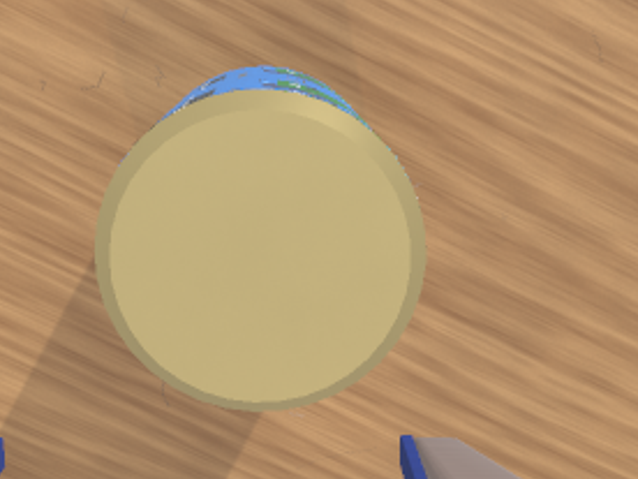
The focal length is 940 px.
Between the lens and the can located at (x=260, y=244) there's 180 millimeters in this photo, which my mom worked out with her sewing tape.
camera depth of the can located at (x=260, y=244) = 180 millimeters
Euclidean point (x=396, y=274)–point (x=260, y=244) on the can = 27 millimeters
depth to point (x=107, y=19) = 262 millimeters
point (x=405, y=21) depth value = 267 millimeters
